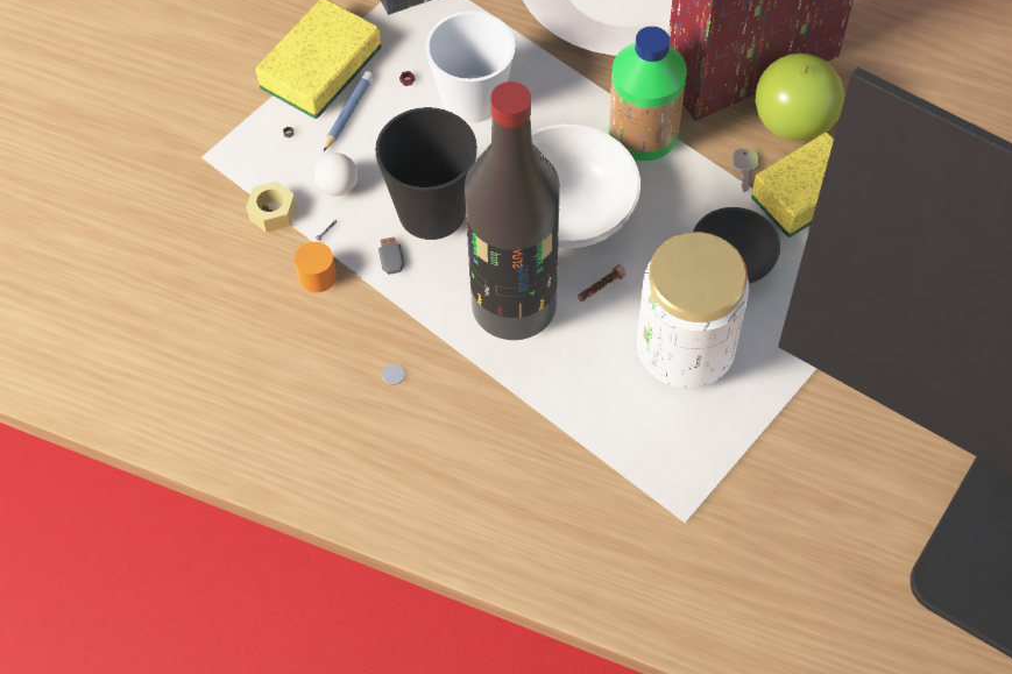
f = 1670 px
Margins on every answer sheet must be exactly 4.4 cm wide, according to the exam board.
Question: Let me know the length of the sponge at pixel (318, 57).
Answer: 11 cm

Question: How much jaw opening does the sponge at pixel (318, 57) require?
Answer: 8 cm

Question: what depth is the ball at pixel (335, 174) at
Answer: 151 cm

